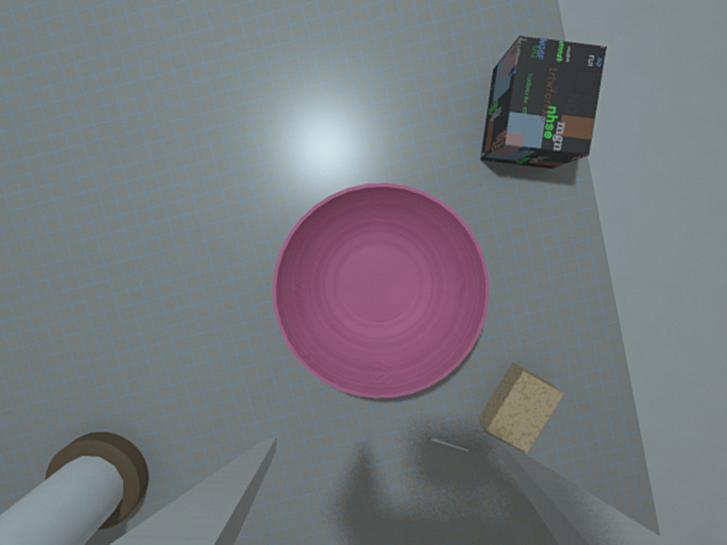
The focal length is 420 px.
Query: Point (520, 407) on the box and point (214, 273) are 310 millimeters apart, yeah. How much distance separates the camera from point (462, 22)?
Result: 376 millimeters
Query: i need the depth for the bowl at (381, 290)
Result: 393 millimeters
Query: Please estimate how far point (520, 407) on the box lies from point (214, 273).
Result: 310 millimeters
